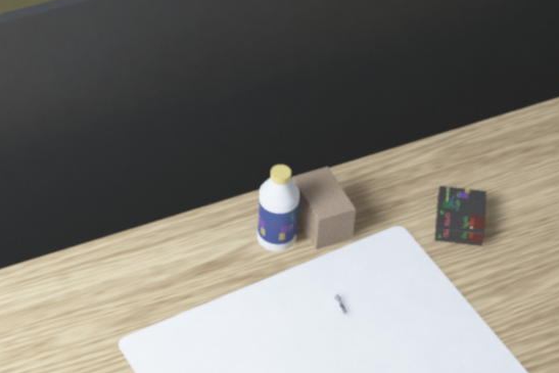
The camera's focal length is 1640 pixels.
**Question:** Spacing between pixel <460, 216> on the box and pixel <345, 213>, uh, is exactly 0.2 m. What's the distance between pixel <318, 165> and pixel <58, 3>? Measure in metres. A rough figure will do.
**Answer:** about 0.7 m

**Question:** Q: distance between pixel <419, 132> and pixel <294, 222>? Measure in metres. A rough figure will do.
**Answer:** about 0.6 m

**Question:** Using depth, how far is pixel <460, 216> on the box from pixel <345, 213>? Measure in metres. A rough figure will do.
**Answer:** 0.2 m

